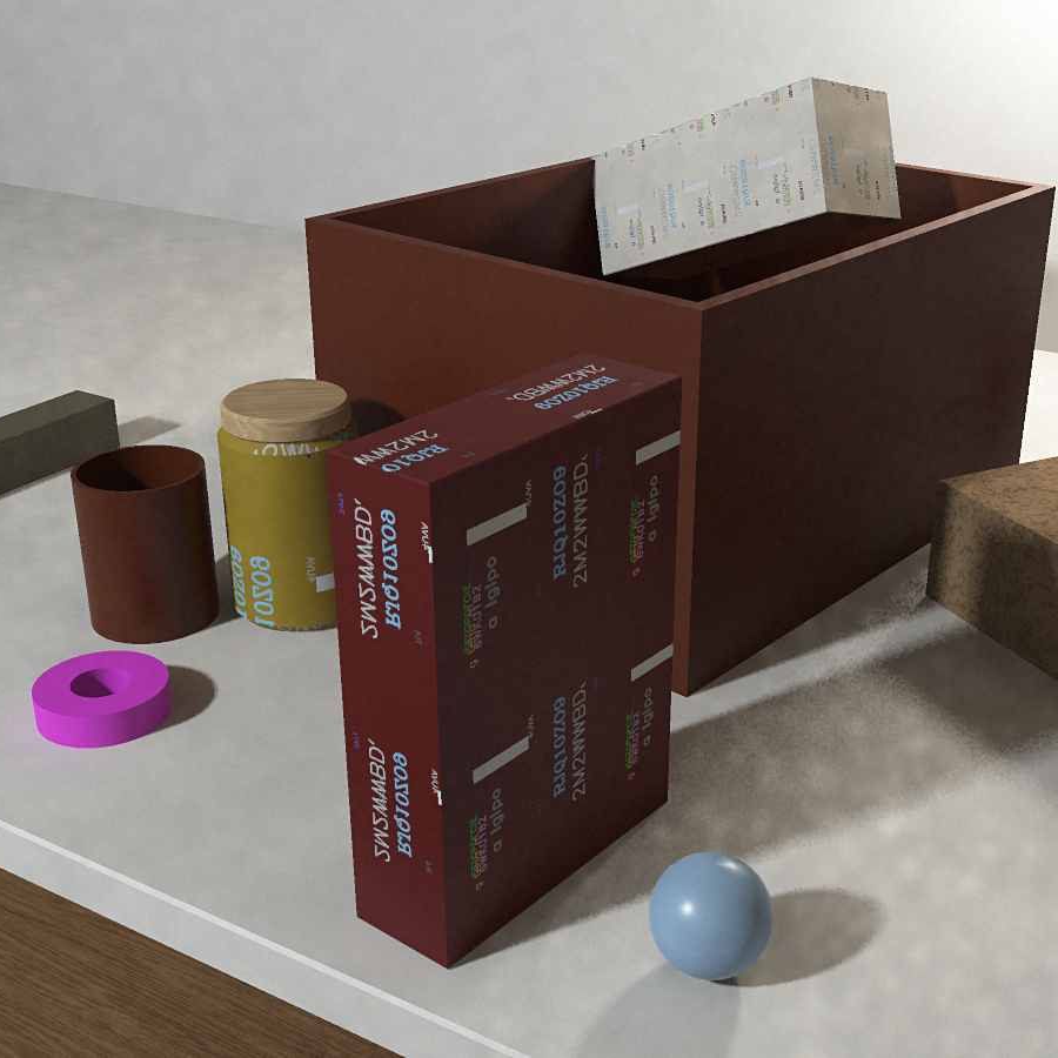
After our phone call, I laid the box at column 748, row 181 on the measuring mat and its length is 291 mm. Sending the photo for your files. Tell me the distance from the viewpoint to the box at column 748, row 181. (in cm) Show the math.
Real size = 29.1 cm (your figure)
Edge pixels: (598, 217), (892, 138)
Apparent size = sqrt((892 - 598)**2 + (217 - 138)**2) = 304 px
Focal length ~ 1530 px
Distance = focal length * real size / apparent size = 1530 * 29.1 / 304 = 146.5 cm
